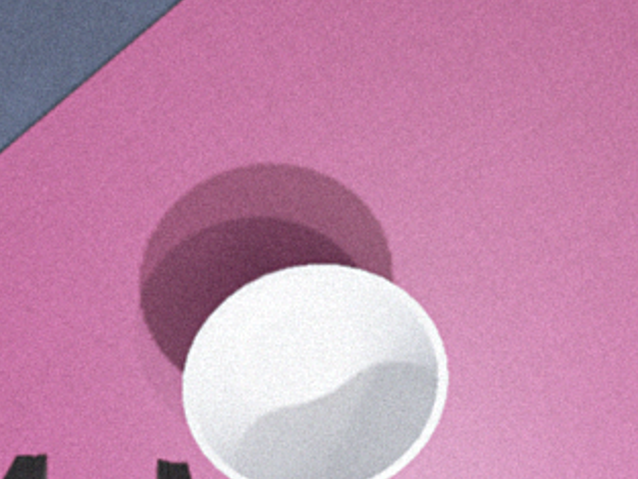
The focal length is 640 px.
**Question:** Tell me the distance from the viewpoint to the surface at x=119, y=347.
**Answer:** 24.8 cm

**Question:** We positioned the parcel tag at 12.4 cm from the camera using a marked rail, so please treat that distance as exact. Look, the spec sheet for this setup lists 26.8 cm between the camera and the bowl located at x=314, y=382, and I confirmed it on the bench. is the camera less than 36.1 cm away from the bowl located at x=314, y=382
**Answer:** yes

